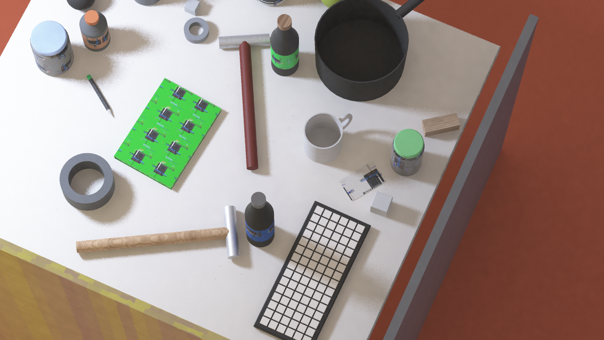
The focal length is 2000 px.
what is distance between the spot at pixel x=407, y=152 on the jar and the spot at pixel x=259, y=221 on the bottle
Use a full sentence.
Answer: The vector from the spot at pixel x=407, y=152 on the jar to the spot at pixel x=259, y=221 on the bottle has a length of 0.35 m.
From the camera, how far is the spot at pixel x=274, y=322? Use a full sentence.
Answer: Relative to the camera, the spot at pixel x=274, y=322 sits at a depth of 4.13 m.
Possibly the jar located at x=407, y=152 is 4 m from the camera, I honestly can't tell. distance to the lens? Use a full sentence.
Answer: The z-distance from the camera to the jar located at x=407, y=152 is 4.14 m.
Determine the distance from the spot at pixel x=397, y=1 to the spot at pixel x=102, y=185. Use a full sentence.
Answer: In the real scene, the spot at pixel x=397, y=1 and the spot at pixel x=102, y=185 are separated by 1.18 m, point to point.
